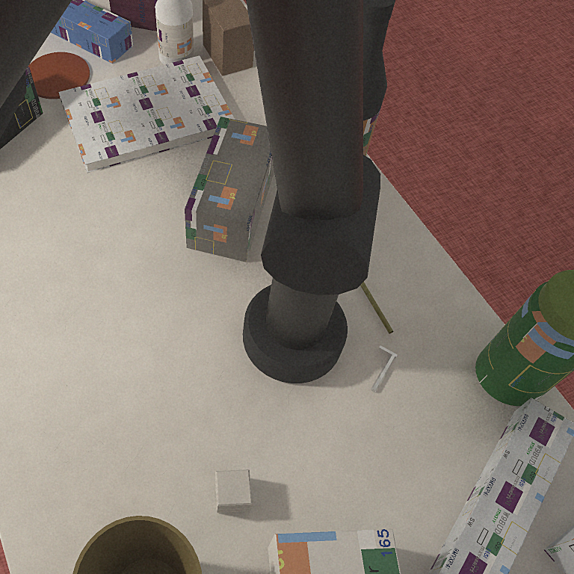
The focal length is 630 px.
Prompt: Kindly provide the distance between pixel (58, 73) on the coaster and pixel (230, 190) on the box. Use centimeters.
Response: roughly 34 cm

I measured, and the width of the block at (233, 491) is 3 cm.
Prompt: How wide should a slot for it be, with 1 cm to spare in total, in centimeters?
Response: 4 cm

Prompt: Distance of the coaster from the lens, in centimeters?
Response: roughly 87 cm

